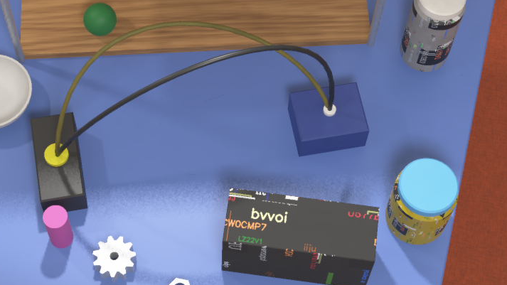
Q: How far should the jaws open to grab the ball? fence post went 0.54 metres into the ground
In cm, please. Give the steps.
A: Depth ≈ 148.9 cm
Endpoints: (83, 19), (116, 19)
Size in pixels = 116 - 83 = 33 px
Focal length ≈ 1170 px
Physical size = depth * size in pixels / focal length = 148.9 * 33 / 1170 = 4.2 cm
